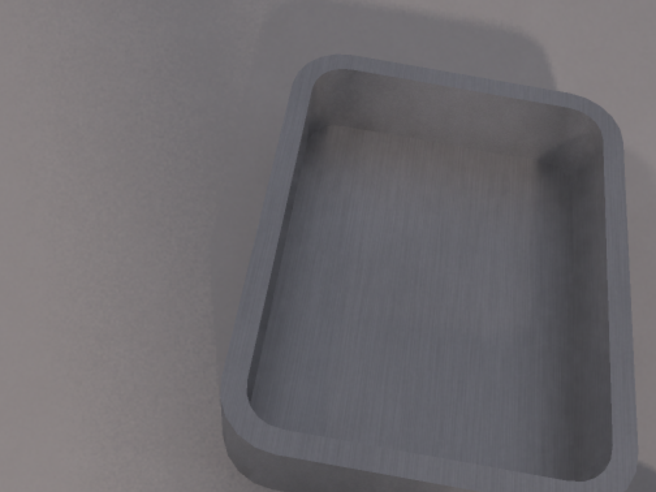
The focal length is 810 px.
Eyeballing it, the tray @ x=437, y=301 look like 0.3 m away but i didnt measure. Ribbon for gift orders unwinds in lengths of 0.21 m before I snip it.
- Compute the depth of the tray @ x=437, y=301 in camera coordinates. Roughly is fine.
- roughly 0.26 m
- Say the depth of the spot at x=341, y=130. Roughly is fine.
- roughly 0.3 m
